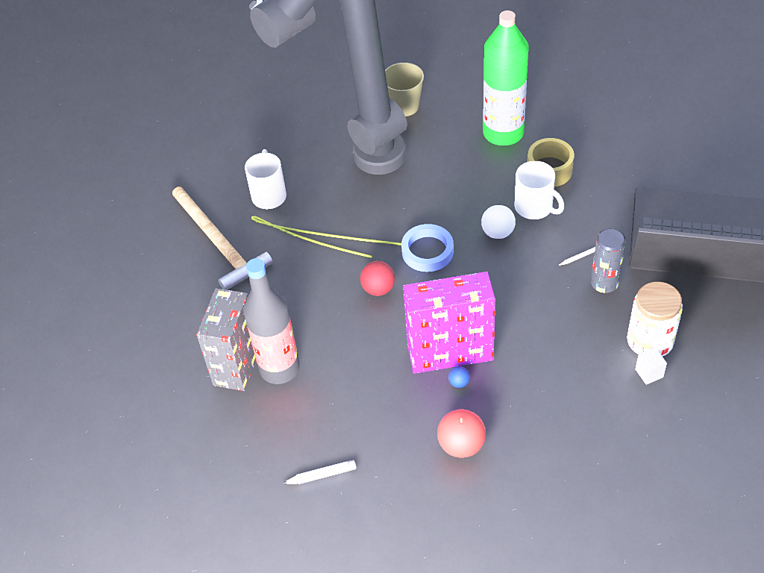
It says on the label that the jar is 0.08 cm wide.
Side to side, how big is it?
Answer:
It looks closer to 0.08 m, so I'd double-check that 0.08 cm.
